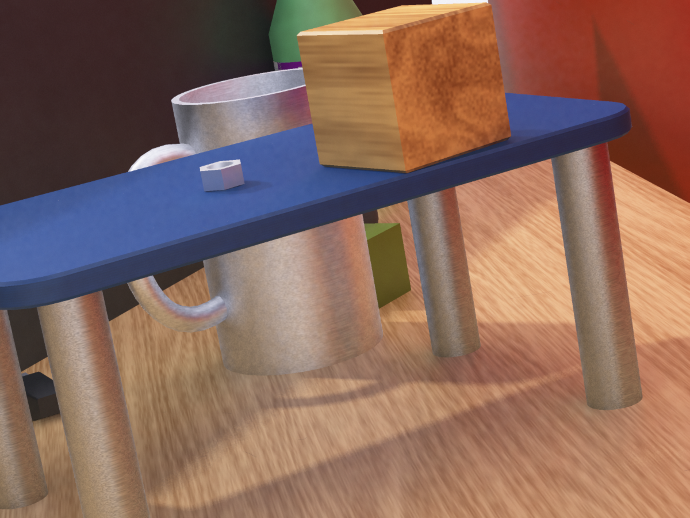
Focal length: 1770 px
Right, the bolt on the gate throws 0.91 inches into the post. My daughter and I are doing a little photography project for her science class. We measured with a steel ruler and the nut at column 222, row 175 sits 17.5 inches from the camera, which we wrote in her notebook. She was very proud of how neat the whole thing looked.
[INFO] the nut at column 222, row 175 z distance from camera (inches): 17.5
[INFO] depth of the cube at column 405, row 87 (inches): 16.7
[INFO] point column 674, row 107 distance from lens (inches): 31.1
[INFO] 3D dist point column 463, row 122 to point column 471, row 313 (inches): 4.6
